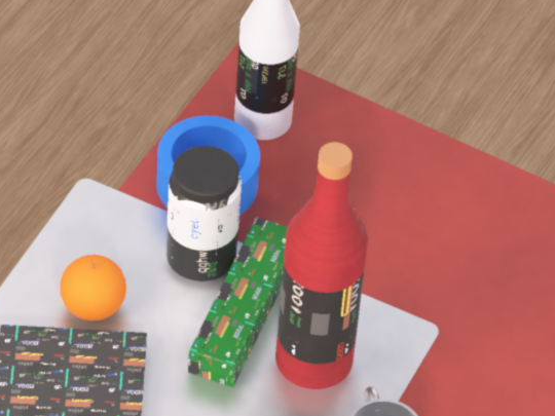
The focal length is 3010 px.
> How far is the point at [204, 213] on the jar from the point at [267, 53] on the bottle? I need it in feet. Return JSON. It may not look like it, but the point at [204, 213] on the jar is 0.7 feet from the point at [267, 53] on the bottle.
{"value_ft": 0.7}
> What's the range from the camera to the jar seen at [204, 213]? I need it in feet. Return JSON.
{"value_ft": 9.9}
